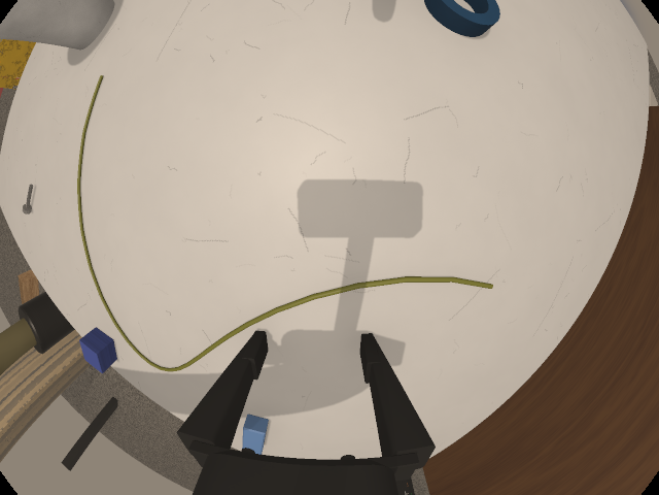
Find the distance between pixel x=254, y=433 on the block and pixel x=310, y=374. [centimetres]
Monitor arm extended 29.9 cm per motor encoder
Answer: Looks like 8.6 cm.
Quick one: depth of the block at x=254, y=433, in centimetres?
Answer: Estimated at 17 cm.
